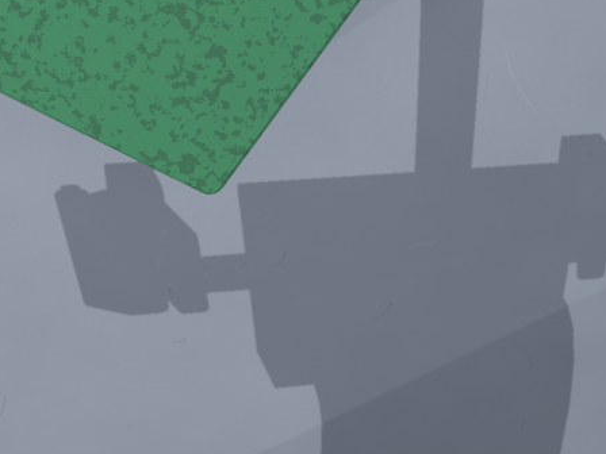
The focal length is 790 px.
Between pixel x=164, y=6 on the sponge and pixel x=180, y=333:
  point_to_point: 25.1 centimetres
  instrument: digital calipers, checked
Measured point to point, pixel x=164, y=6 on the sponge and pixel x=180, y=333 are 25.1 centimetres apart.
